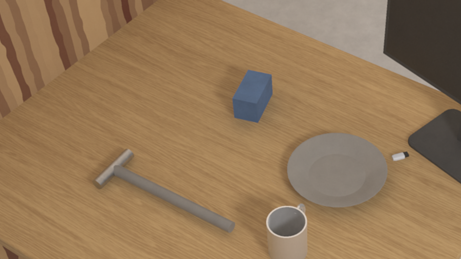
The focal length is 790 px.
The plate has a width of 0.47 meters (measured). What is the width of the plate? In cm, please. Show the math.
True span ~ 47.0 cm (from the question)
There's nothing to calculate: the width is 47.0 cm.
